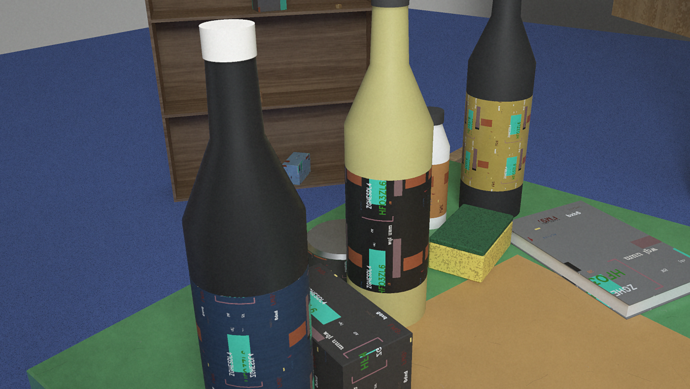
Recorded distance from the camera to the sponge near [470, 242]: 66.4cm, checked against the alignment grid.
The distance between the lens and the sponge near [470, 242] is 66.4cm.
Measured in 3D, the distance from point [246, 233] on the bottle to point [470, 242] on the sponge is 35.1cm.
